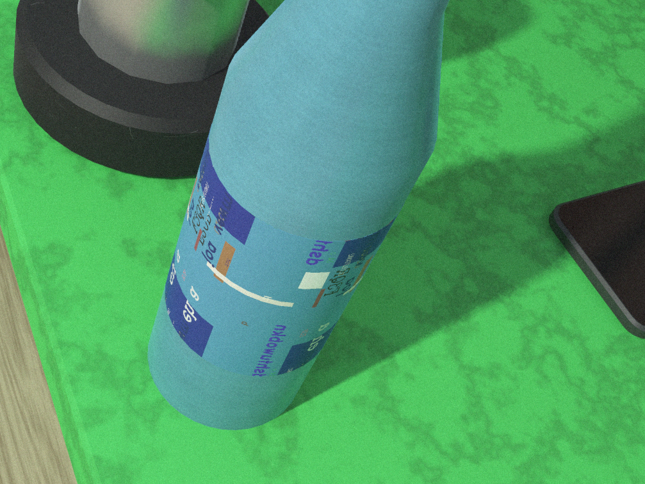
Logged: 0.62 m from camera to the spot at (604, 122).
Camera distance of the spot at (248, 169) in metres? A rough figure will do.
around 0.29 m

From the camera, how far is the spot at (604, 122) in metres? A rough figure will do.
0.62 m

